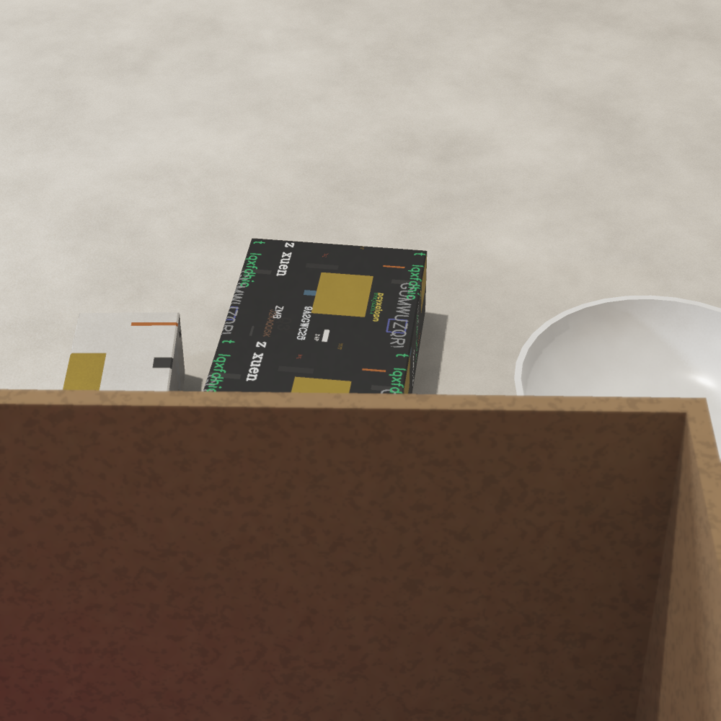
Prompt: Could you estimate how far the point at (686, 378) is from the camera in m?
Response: 0.754 m.

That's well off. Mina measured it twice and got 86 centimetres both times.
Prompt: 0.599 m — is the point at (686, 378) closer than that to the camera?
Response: No.

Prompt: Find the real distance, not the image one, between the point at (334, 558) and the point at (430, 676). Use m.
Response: 0.065 m.

